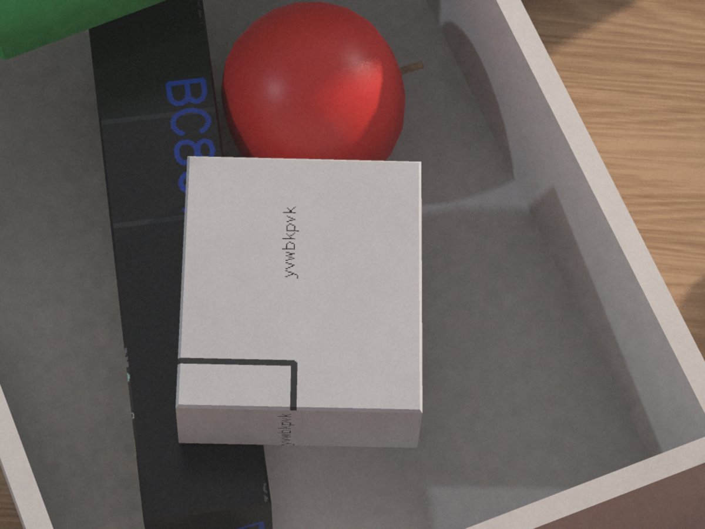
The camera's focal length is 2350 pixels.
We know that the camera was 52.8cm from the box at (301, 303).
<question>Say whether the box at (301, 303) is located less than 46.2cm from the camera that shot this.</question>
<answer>nope</answer>
